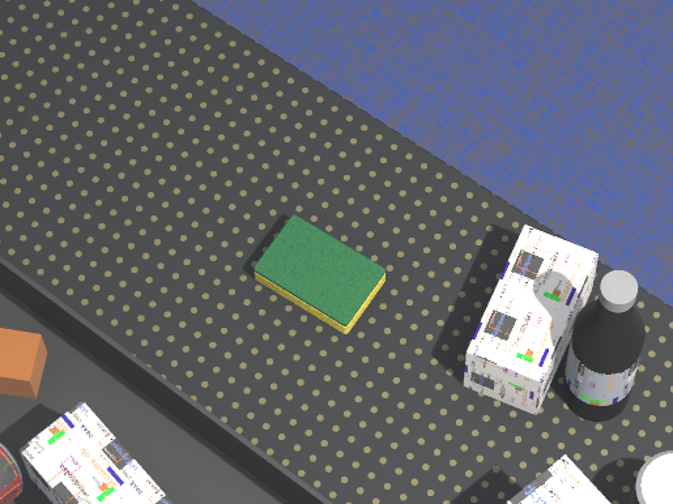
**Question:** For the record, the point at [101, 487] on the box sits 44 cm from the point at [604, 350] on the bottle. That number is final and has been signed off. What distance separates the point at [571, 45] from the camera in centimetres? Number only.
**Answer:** 341

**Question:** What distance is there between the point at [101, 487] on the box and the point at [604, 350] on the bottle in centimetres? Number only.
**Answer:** 44

